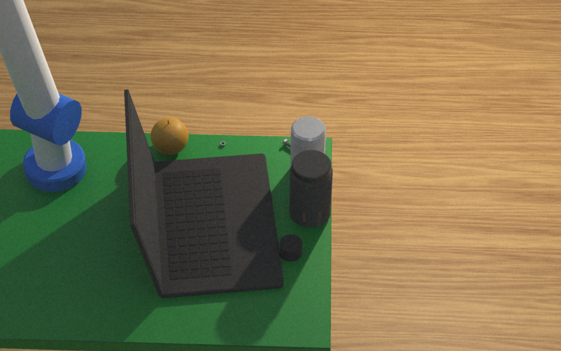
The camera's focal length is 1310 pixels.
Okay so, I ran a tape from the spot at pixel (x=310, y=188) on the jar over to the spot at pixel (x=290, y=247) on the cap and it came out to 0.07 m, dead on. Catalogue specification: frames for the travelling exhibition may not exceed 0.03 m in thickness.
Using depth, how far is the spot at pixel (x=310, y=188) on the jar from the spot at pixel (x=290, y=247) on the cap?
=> 0.07 m.
